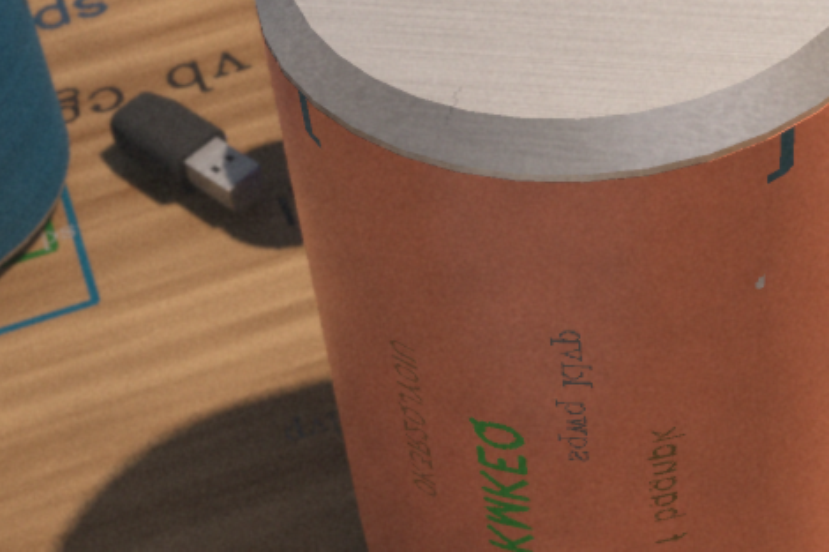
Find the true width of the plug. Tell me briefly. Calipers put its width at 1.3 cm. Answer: 1.3 cm
